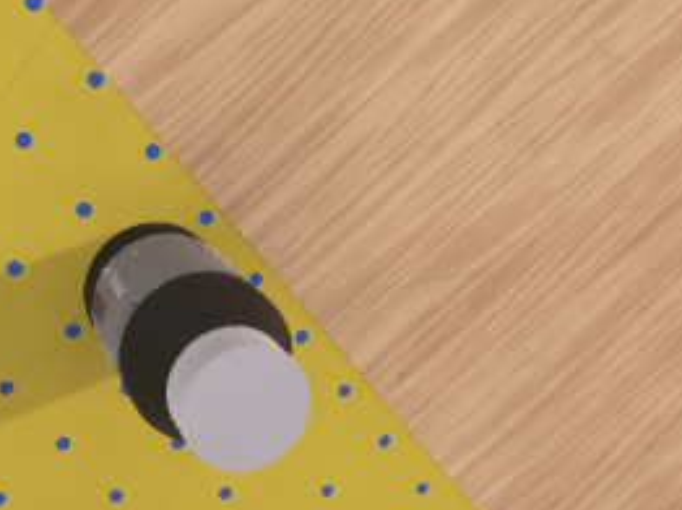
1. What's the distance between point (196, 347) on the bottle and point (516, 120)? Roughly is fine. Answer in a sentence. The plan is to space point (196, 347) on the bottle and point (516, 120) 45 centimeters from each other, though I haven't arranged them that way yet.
It's about 16 centimeters.
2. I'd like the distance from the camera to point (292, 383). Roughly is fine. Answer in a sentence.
It's 22 centimeters away.
